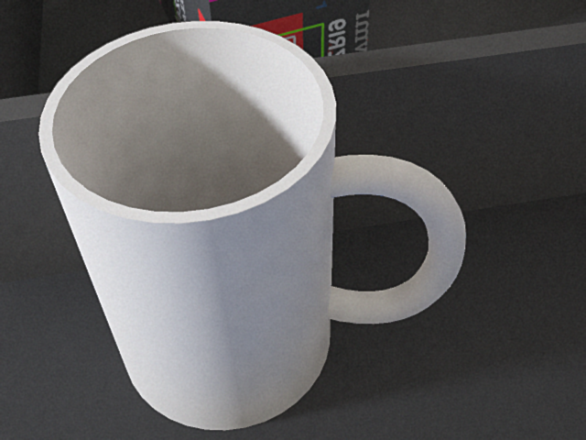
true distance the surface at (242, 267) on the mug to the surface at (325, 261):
0.038 m
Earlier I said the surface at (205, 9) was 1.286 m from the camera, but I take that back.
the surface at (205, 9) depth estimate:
0.277 m
